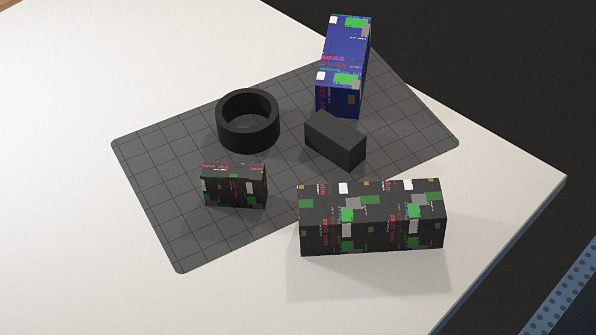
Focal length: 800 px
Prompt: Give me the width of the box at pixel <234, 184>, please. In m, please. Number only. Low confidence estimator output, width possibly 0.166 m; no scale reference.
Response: 0.091

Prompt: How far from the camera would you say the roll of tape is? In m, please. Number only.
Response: 1.263

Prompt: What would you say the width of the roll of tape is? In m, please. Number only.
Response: 0.094

